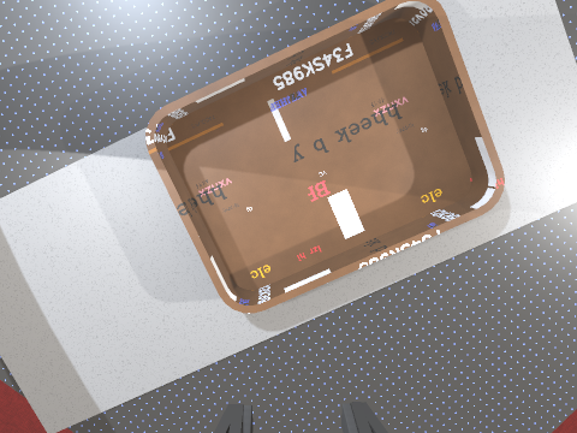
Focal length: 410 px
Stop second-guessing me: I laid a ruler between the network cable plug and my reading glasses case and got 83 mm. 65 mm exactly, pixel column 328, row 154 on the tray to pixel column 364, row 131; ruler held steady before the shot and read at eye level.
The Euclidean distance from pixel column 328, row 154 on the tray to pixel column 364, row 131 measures 65 mm.
